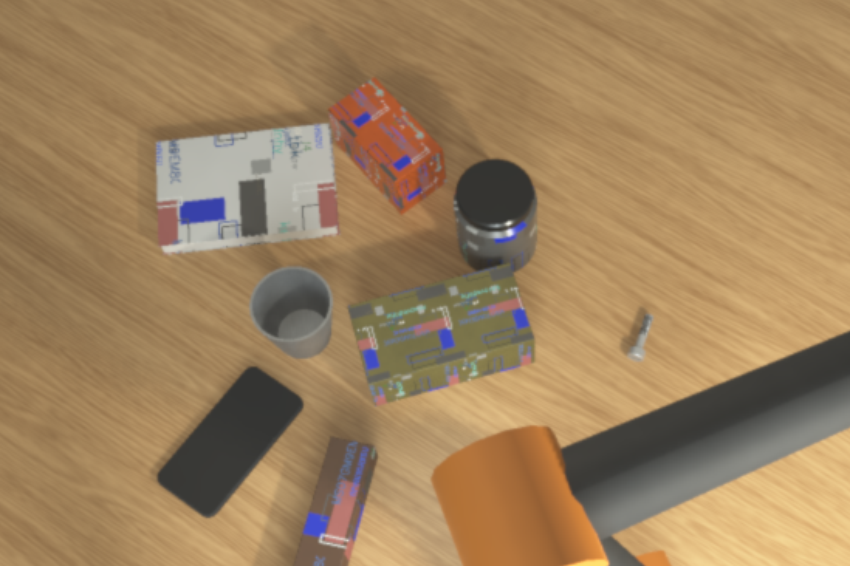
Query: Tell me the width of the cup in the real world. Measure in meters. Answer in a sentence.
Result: Edge to edge, the cup spans 0.09 m.
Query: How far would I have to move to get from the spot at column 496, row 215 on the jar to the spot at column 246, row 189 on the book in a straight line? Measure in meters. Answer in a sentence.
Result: The Euclidean distance from the spot at column 496, row 215 on the jar to the spot at column 246, row 189 on the book measures 0.31 m.
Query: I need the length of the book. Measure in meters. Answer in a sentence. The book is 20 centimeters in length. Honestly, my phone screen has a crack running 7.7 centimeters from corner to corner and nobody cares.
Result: Along its longest axis, the book measures 0.2 m.
